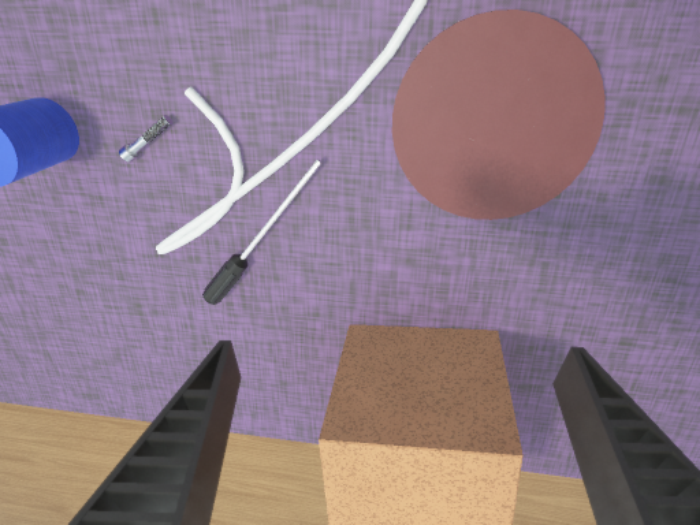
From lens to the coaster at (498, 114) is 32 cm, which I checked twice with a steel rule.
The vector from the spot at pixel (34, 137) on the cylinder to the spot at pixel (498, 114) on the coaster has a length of 32 cm.
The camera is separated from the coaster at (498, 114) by 32 cm.
